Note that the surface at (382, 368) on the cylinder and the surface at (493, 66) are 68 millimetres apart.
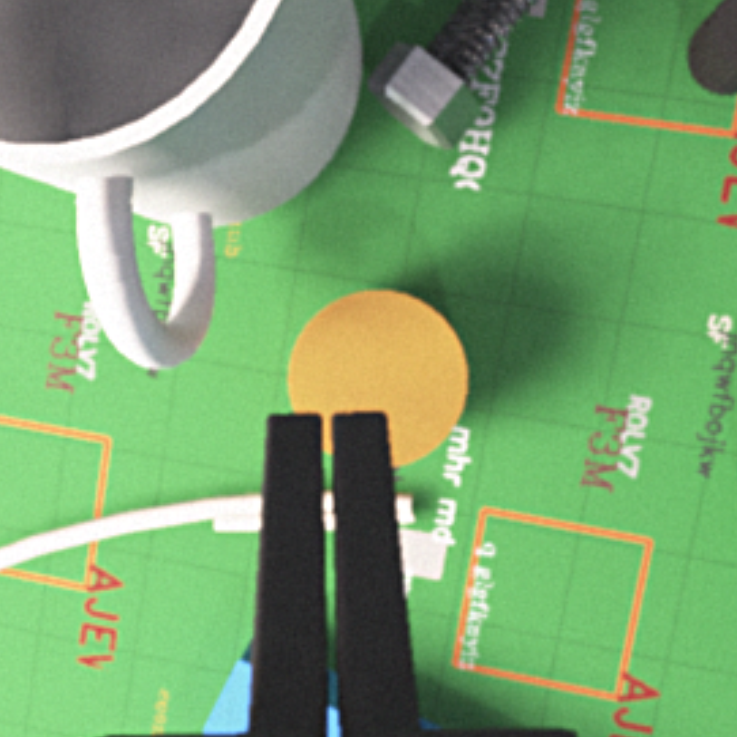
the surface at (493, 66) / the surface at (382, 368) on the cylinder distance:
68 millimetres
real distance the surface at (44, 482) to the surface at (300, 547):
150 millimetres
